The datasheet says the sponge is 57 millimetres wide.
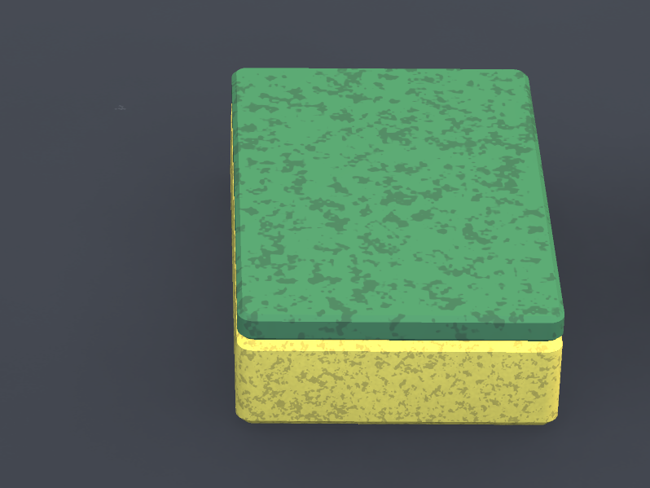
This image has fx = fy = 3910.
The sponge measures 57 millimetres across.
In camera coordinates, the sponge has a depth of 691 millimetres.
